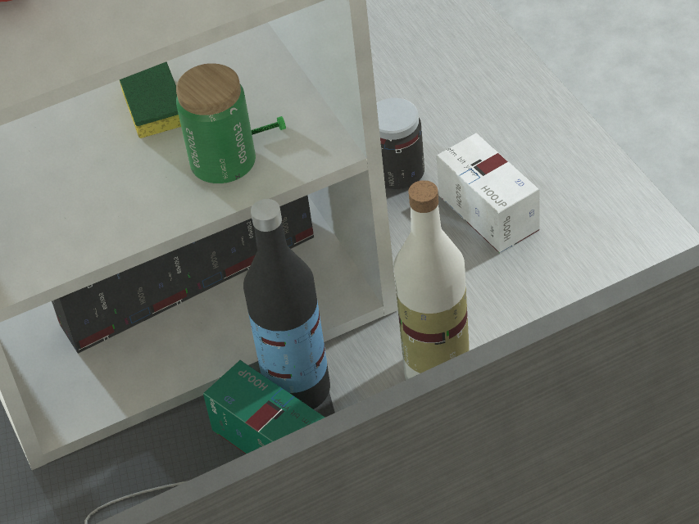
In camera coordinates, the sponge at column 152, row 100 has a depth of 189 centimetres.
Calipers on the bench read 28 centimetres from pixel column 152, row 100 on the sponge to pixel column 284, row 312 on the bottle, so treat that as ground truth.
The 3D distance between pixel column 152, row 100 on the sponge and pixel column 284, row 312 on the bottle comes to 28 centimetres.
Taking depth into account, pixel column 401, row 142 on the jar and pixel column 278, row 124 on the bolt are 27 centimetres apart.
